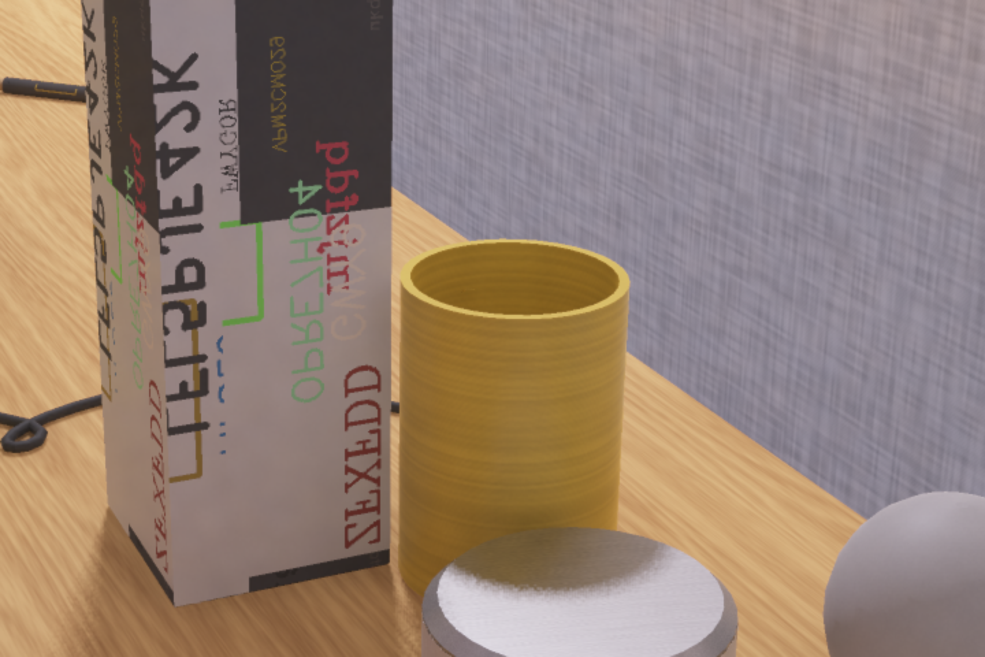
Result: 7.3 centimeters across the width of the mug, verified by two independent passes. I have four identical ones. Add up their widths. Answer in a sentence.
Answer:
That would be 29.2 centimeters.
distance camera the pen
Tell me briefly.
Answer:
122 centimeters from the camera.
